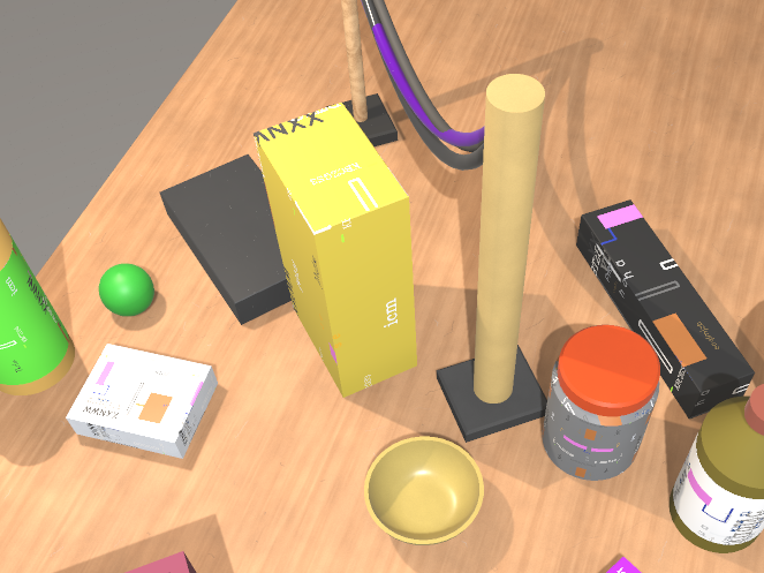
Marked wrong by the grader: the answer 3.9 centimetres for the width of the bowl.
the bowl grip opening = 8.2 centimetres.
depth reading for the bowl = 65.4 centimetres.
